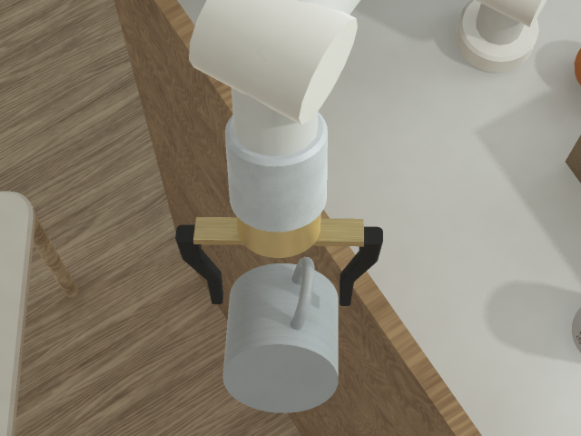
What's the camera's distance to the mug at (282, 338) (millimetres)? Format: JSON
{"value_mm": 865}
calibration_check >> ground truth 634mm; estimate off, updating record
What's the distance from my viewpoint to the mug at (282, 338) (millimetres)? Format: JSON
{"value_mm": 634}
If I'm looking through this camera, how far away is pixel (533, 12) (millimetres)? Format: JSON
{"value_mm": 911}
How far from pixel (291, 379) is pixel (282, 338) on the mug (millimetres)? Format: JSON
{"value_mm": 33}
